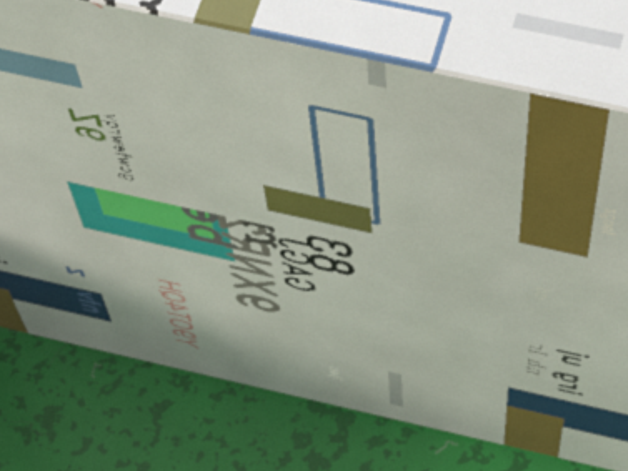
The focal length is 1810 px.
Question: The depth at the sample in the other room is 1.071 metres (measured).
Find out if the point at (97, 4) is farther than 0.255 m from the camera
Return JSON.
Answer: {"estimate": true}

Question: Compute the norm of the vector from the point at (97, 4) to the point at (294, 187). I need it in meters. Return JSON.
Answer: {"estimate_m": 0.071}

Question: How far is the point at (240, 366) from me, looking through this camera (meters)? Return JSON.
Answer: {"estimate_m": 0.533}

